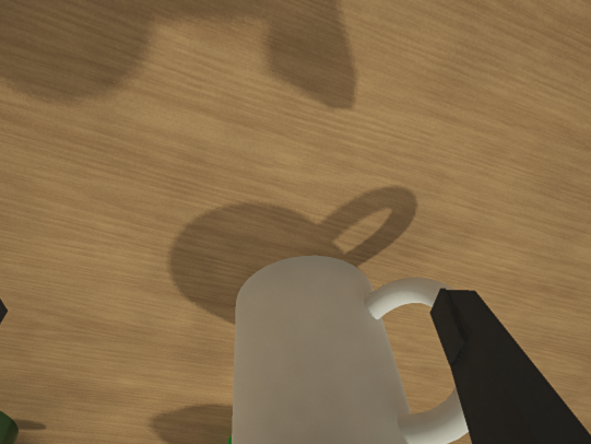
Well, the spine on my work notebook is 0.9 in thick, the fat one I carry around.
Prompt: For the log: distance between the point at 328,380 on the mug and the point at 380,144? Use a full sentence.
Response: Between the point at 328,380 on the mug and the point at 380,144, the distance is 3.3 in.

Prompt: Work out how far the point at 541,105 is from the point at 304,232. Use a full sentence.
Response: The vector from the point at 541,105 to the point at 304,232 has a length of 3.8 in.

